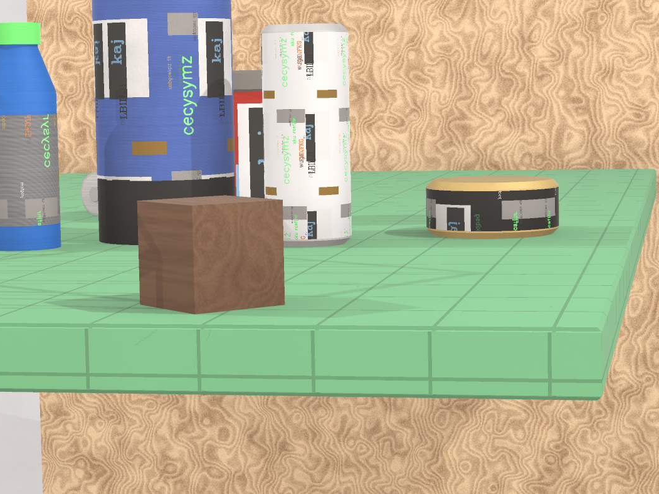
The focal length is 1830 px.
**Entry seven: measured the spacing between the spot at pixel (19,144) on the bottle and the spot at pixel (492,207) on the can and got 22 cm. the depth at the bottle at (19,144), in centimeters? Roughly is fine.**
84 cm.

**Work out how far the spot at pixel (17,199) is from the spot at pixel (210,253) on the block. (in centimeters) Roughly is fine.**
Straight line: 26 cm.

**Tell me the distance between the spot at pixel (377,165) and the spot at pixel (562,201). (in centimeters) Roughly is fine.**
It comes to 41 cm.

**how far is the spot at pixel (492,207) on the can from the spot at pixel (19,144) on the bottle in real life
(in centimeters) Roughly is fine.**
Straight line: 22 cm.

